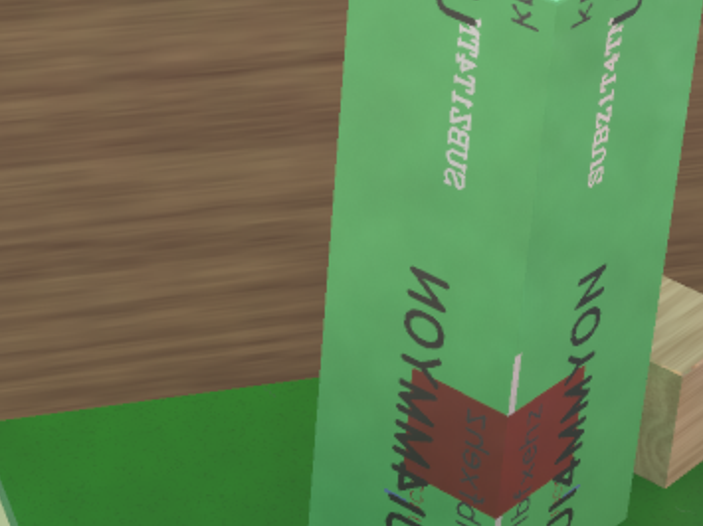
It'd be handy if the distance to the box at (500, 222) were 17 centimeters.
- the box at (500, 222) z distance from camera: 81 centimeters.
